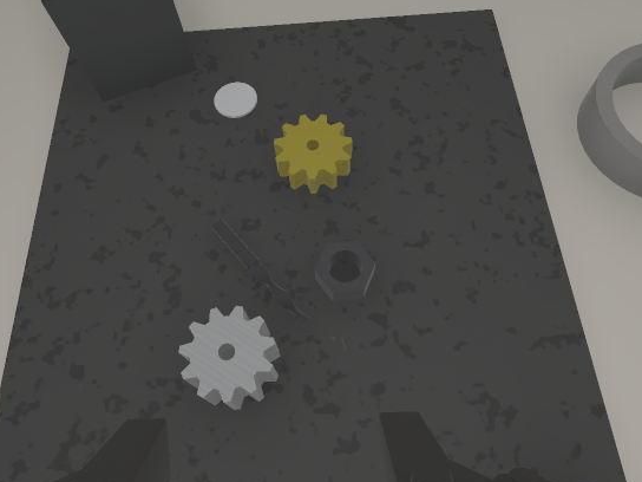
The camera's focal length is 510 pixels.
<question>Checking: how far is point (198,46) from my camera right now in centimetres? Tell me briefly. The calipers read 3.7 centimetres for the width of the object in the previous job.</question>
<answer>32.9 centimetres or so.</answer>
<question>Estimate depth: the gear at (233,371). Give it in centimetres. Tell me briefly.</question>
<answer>21.6 centimetres.</answer>
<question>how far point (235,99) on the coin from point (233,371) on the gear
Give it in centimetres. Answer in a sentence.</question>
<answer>I get 16.7 centimetres.</answer>
